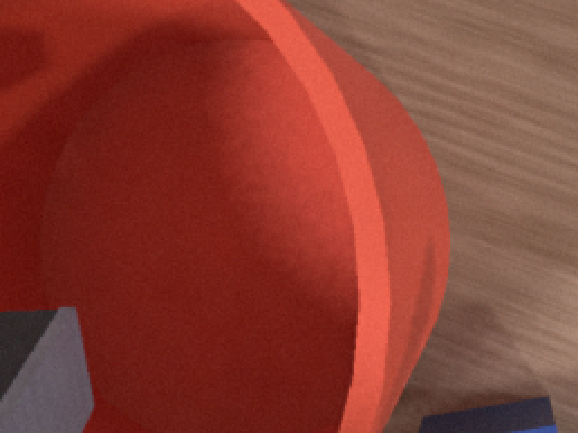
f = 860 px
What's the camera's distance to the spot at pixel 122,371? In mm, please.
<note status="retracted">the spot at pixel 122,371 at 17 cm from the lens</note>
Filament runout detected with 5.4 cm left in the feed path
188 millimeters
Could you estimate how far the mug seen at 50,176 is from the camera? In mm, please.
190 millimeters
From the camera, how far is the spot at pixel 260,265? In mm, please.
180 millimeters
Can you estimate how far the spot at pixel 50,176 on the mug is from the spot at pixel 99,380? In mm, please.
44 millimeters
